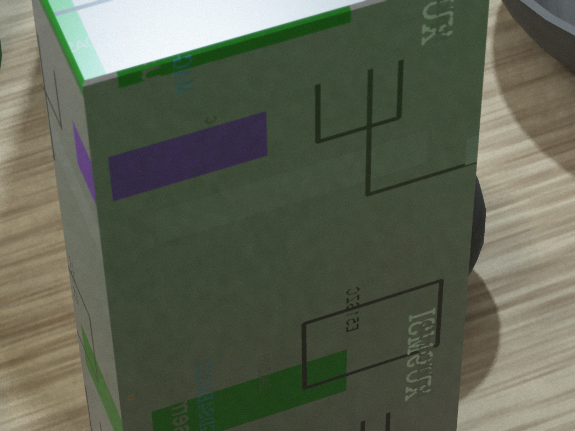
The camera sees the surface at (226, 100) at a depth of 18 inches.
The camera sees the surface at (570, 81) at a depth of 28 inches.
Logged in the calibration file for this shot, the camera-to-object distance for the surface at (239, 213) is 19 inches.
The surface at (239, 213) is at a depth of 19 inches.
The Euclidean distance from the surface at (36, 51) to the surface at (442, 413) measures 9 inches.
